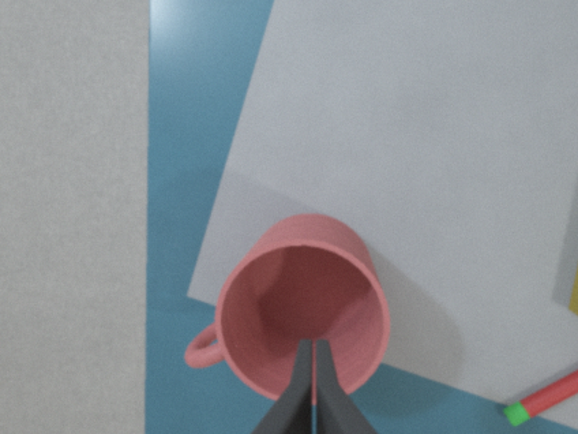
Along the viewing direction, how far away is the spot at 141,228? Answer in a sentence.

The camera depth at the spot at 141,228 is 101.7 cm.

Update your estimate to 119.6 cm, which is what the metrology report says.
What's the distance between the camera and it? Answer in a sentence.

In camera coordinates, the spot at 141,228 has a depth of 119.6 cm.

